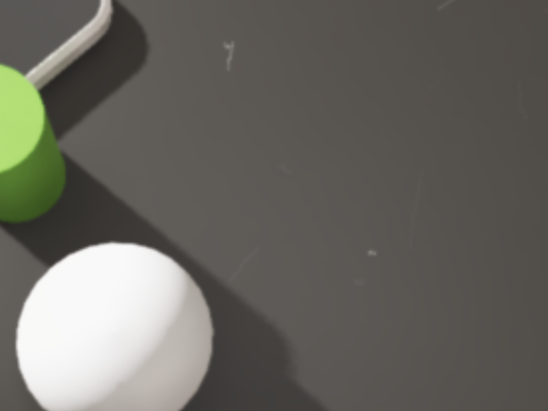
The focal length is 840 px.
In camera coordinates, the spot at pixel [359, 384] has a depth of 20 centimetres.
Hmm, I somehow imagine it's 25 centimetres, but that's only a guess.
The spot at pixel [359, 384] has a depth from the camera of 20 centimetres.
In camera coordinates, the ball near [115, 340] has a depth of 16 centimetres.
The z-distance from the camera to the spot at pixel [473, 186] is 22 centimetres.
